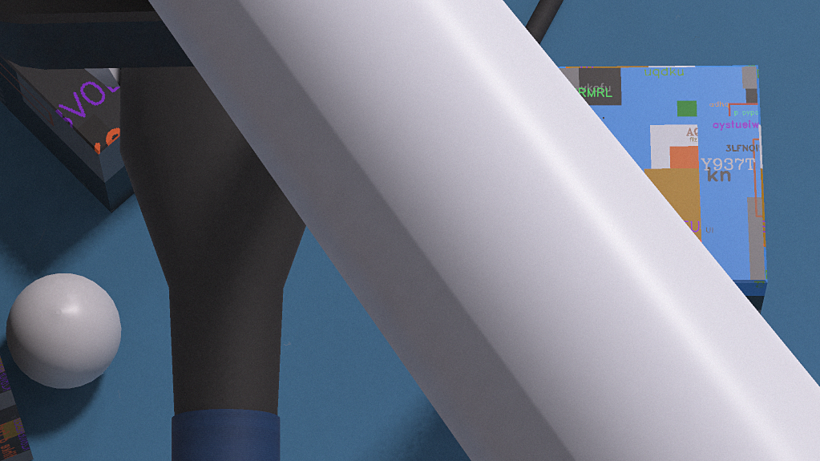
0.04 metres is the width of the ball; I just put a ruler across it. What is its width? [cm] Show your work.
Actual span ≈ 4.0 cm (your figure)
There's nothing to calculate: the width is 4.0 cm.
